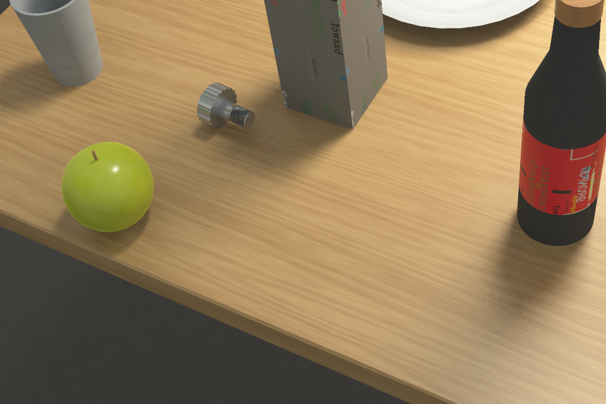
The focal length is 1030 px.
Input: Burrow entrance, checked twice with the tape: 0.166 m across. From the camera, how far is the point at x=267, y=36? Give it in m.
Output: 0.998 m
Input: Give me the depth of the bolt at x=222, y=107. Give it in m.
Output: 0.909 m
